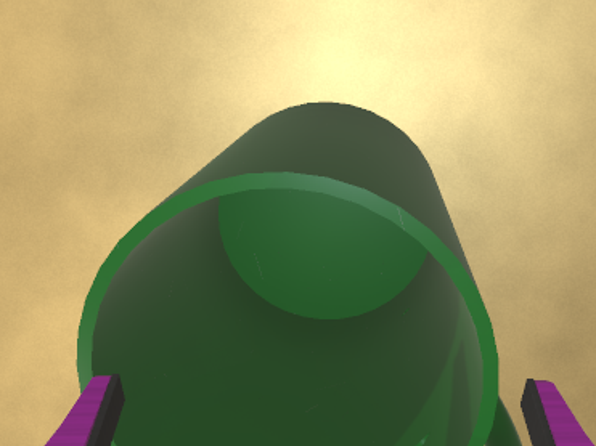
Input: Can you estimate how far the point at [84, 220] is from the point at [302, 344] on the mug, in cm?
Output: Around 9.3 cm.
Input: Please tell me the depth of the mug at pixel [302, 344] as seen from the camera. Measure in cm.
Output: Around 22.1 cm.
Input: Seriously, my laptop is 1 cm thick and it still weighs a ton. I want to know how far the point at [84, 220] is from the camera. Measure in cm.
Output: Around 24.4 cm.
